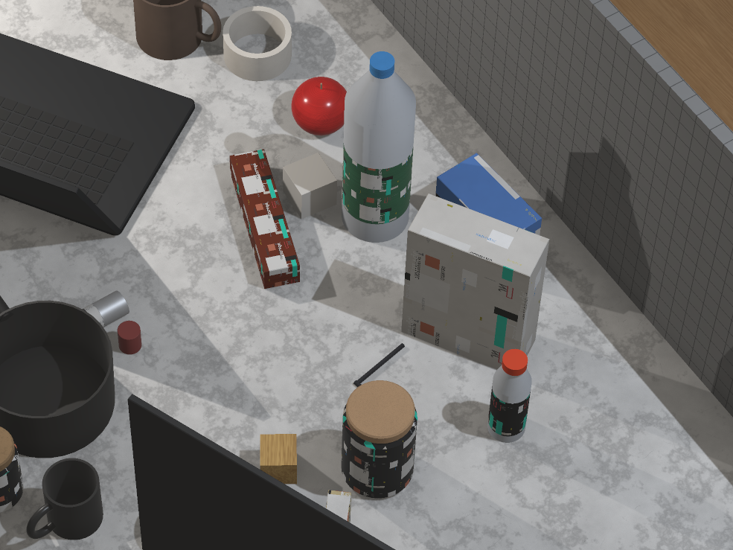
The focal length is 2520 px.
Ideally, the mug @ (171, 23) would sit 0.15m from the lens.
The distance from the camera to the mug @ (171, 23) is 3.37m.
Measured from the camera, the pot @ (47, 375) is 3.12m away.
